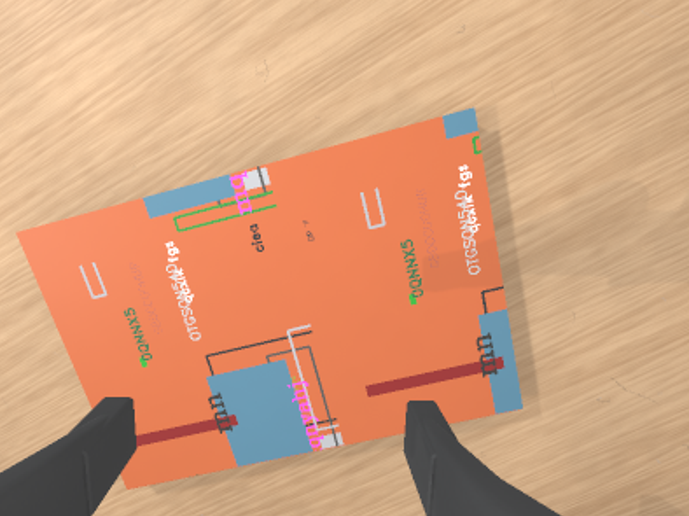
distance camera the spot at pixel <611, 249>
Around 23.8 cm
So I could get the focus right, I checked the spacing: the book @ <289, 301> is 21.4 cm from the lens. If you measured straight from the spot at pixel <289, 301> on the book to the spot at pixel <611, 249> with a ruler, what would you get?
Around 16.4 cm
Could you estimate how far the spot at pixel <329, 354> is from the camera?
Around 22 cm
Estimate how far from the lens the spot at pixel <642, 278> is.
Around 23.1 cm
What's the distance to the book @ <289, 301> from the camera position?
21.4 cm
